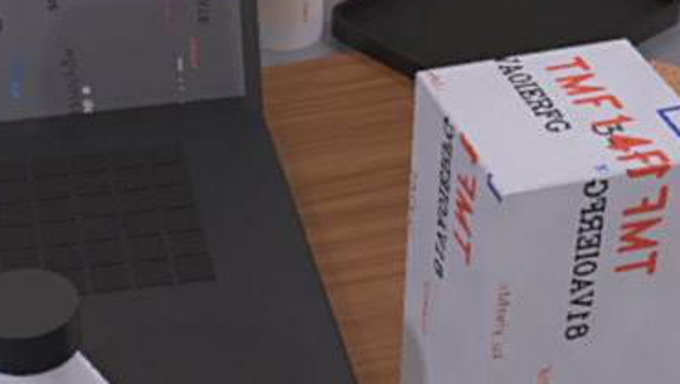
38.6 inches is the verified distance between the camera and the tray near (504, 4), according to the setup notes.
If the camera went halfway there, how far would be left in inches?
19.3 inches

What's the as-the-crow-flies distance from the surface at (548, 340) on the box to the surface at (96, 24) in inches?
15.4 inches

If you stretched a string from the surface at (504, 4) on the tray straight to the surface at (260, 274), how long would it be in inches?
11.6 inches

